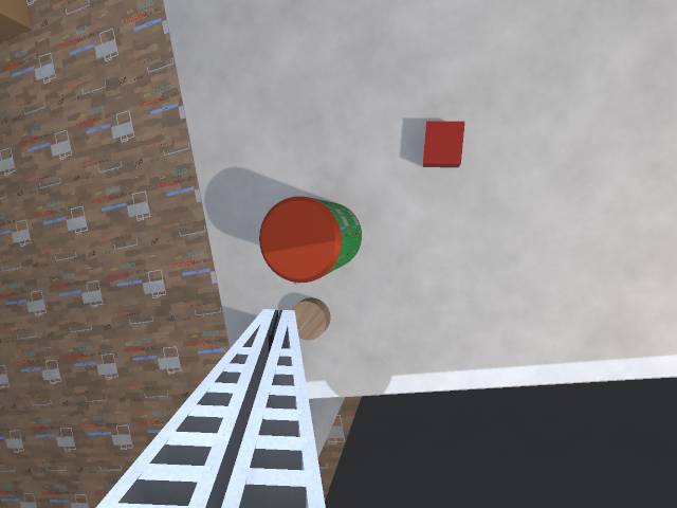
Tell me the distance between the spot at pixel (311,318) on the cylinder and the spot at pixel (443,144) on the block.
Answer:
roughly 22.8 centimeters
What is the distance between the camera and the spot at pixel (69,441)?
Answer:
roughly 173.5 centimeters
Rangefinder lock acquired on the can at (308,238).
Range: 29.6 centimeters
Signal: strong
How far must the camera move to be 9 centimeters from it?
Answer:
20.6 centimeters
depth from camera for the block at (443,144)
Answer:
roughly 34.4 centimeters
